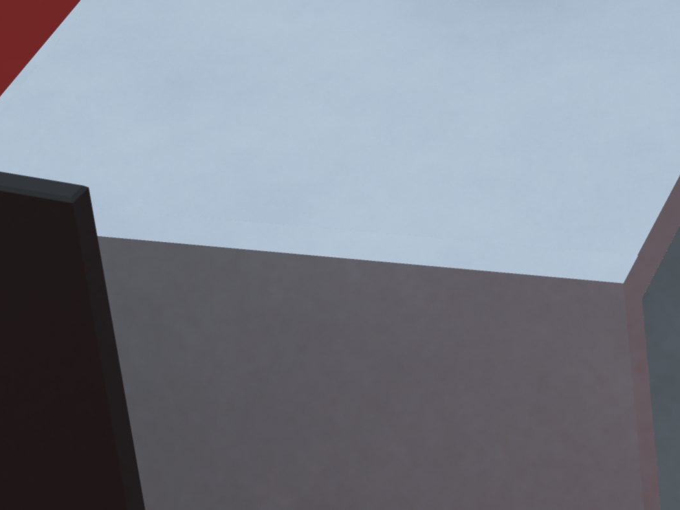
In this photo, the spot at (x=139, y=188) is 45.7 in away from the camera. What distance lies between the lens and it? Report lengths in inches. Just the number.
45.7
